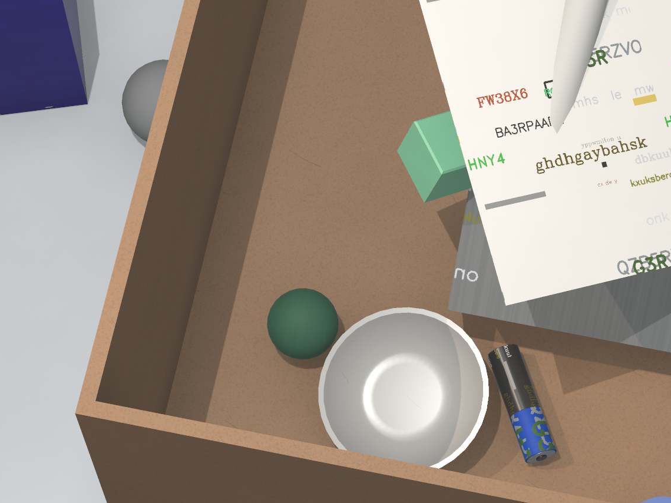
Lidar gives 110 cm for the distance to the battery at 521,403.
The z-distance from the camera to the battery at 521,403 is 110 cm.
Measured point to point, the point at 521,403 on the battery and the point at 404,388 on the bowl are 5.8 cm apart.
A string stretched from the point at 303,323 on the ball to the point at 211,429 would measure 19.3 cm.
